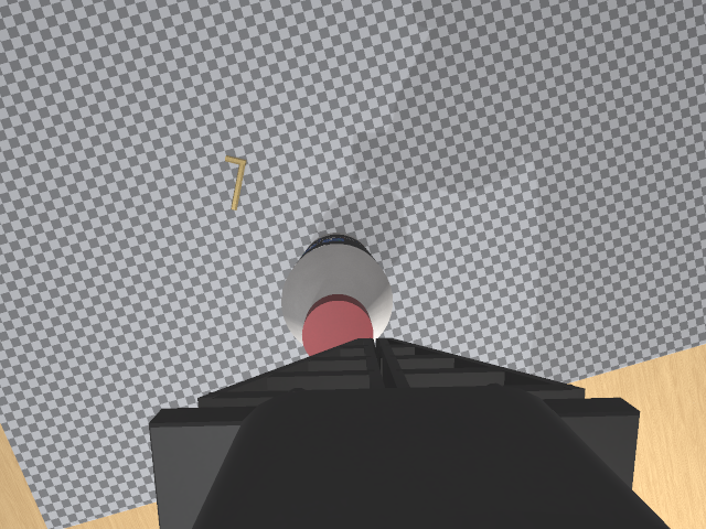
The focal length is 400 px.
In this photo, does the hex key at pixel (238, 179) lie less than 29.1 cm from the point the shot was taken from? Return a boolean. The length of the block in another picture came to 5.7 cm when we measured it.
False.
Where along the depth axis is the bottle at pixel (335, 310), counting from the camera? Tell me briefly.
Estimated at 16.5 cm.
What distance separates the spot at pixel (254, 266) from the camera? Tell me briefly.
Its depth is about 35.8 cm.
